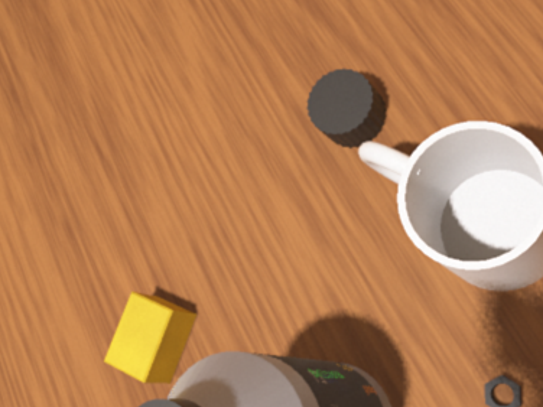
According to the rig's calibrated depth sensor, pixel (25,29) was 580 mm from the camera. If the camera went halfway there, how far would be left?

290 mm

